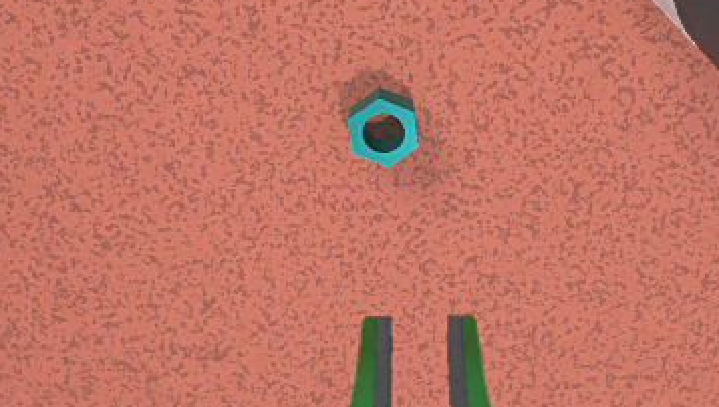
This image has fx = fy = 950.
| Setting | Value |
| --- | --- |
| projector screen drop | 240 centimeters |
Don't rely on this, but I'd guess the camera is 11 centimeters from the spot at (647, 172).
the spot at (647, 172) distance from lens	29 centimeters
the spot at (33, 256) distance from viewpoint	31 centimeters
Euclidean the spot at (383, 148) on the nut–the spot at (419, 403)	10 centimeters
